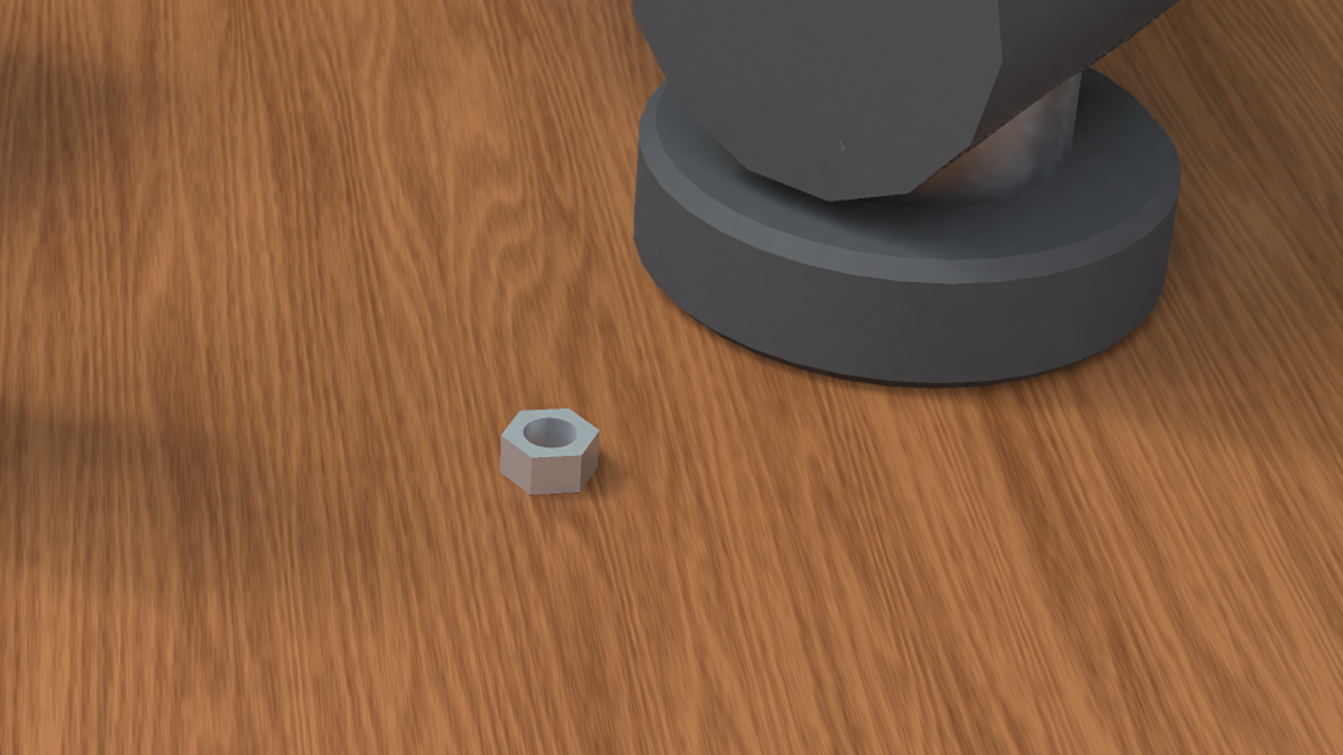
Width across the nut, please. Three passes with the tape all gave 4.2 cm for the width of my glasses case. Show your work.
Depth ≈ 74.6 cm
Opposite edges: (501, 451), (597, 451)
Size in pixels = 597 − 501 = 96 px
Focal length ≈ 3360 px
Physical size = depth × size in pixels / focal length = 74.6 × 96 / 3360 = 2.1 cm
